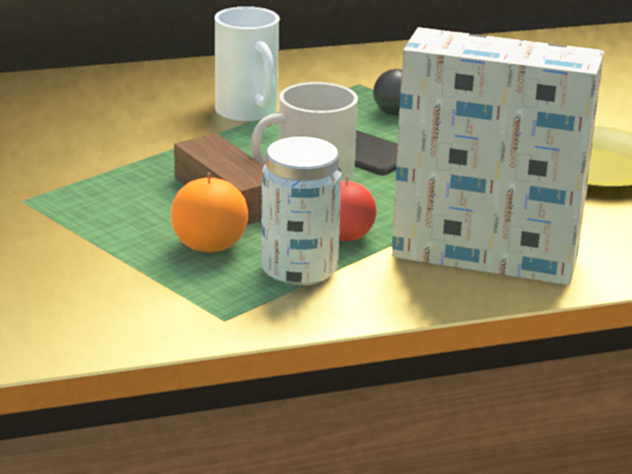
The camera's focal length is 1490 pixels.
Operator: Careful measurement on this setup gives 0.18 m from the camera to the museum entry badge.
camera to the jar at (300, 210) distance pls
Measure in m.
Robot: It's about 1.33 m away.
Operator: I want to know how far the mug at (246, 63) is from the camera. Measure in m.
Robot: I'd say 1.68 m.
